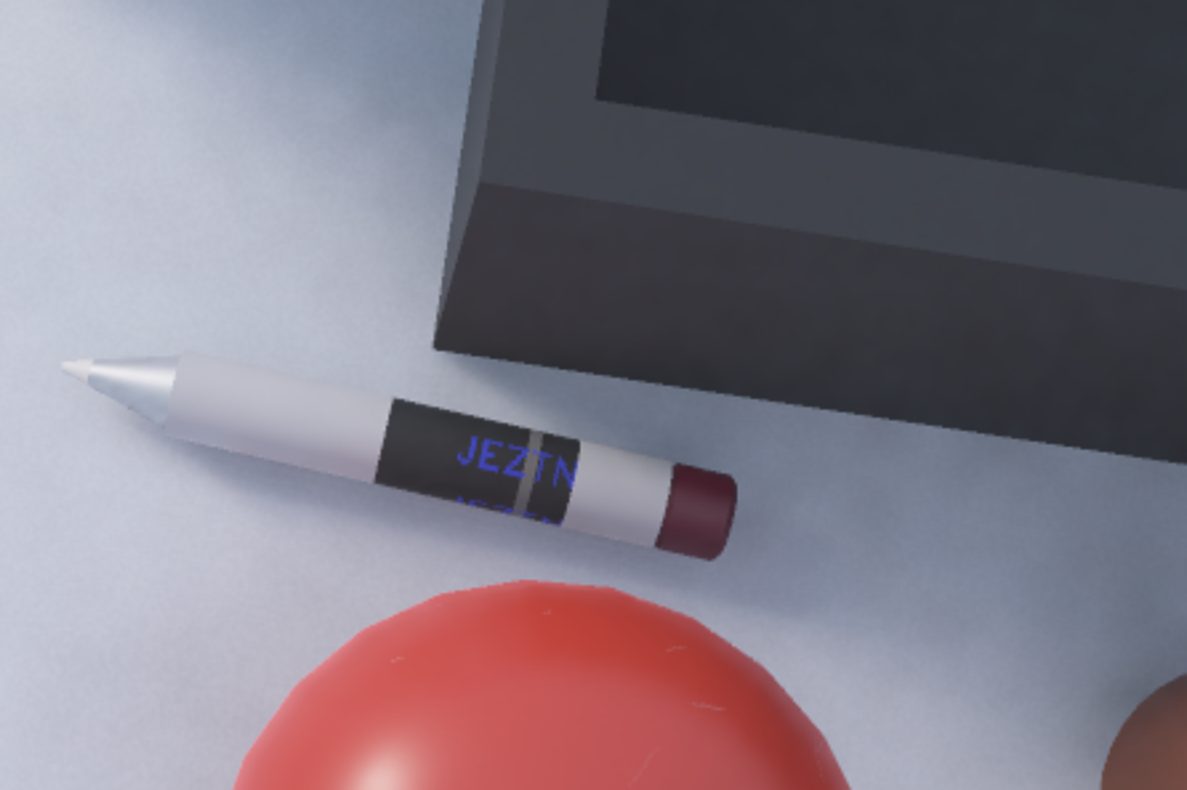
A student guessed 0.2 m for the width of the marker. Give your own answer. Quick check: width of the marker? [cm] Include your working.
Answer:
Depth ≈ 32.3 cm
Opposite edges: (388, 484), (406, 403)
Apparent span = √((406 - 388)² + (484 - 403)²) = 83 px
Focal length ≈ 2320 px
Actual span = depth × apparent span / focal length = 32.3 × 83 / 2320 = 1.2 cm
